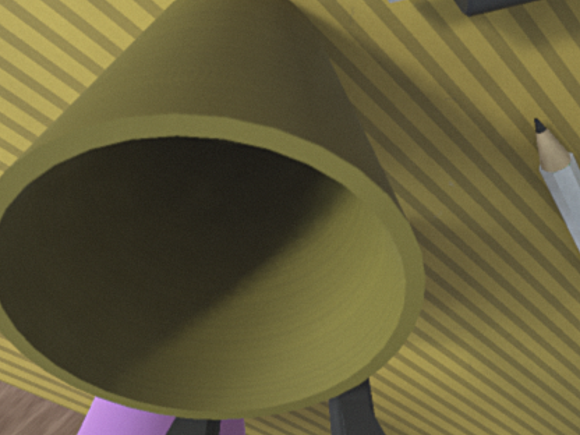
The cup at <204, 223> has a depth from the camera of 14cm.
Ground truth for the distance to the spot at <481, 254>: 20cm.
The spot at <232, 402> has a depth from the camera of 11cm.
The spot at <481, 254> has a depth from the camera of 20cm.
